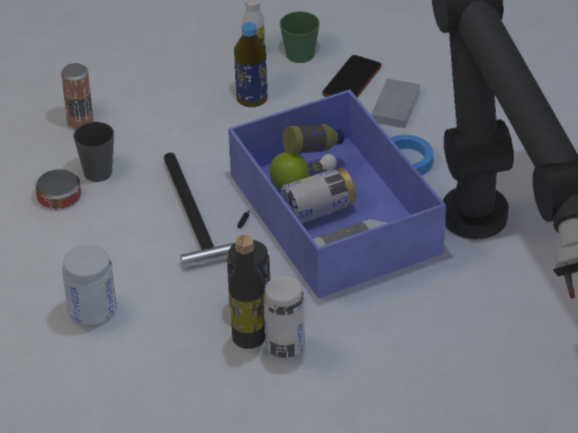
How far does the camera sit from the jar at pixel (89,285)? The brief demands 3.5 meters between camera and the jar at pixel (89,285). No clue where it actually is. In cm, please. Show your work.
True size ≈ 14.3 cm
Opposite edges: (84, 245), (93, 324)
Size in pixels = √((93 - 84)² + (324 - 245)²) = 80 px
Focal length ≈ 1920 px
Depth = focal length × true size / size in pixels = 1920 × 14.3 / 80 = 343.2 cm
